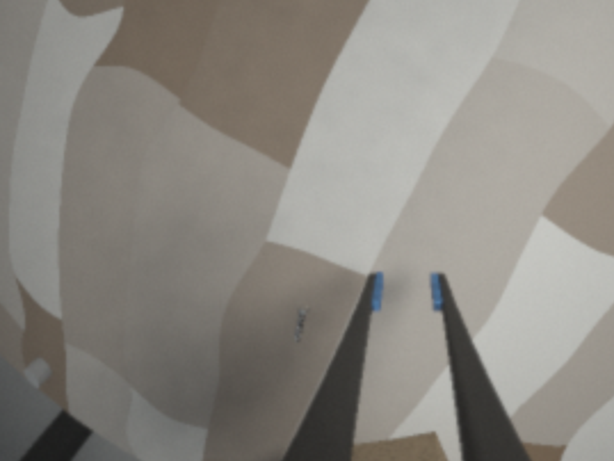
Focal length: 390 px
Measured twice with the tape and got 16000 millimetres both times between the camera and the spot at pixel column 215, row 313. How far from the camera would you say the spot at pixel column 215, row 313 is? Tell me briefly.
16000 millimetres can't be right. It looks like about 184 millimetres.
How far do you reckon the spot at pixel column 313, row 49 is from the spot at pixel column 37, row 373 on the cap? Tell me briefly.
That's roughly 296 millimetres.
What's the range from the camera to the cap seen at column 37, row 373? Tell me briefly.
241 millimetres or so.
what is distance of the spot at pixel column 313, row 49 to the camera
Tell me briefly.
That's 131 millimetres.
